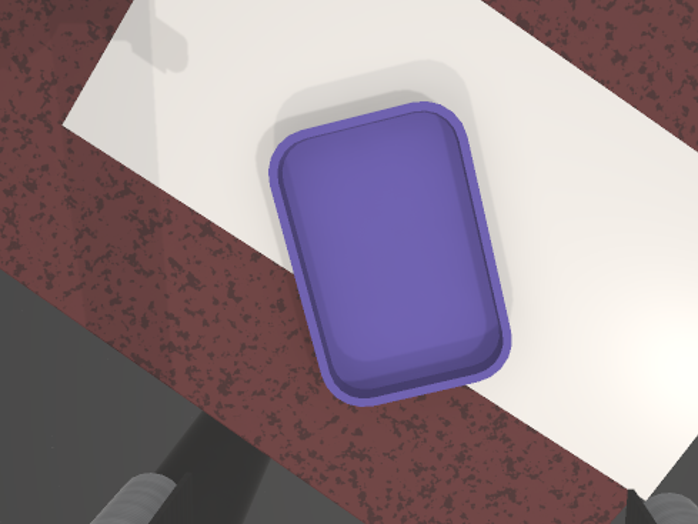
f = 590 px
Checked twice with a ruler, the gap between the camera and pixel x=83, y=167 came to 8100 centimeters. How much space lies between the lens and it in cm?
About 40.5 centimeters, going by the photo. Is 8100 centimeters a typo?

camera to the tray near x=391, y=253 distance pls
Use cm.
Roughly 39.3 centimeters.

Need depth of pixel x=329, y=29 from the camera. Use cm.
Roughly 37.3 centimeters.

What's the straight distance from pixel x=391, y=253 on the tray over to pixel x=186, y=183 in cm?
Roughly 14.4 centimeters.

